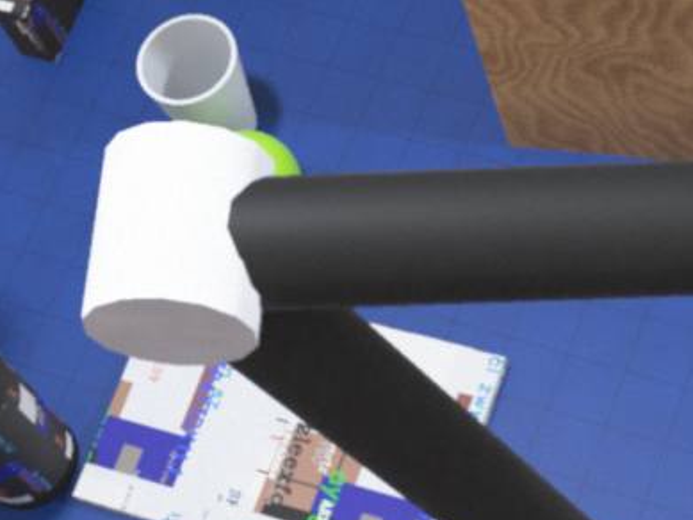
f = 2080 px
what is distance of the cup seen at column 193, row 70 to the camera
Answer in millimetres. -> 1475
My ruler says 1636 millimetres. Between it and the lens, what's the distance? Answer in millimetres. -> 1636
